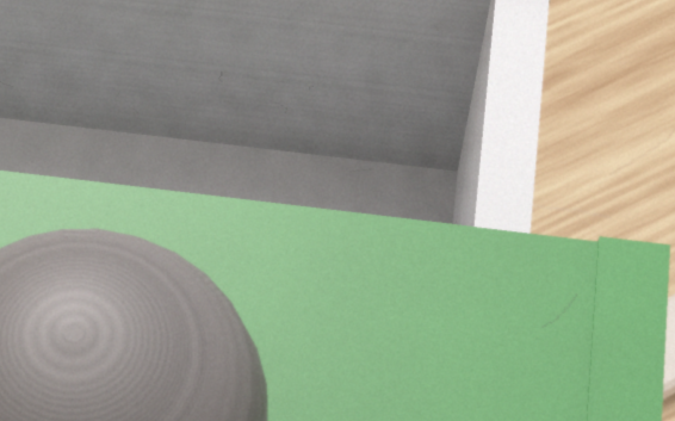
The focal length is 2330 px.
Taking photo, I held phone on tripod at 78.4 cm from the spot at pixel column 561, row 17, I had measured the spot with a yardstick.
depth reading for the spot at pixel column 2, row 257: 22.2 cm
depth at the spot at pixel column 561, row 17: 78.4 cm
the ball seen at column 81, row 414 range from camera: 21 cm
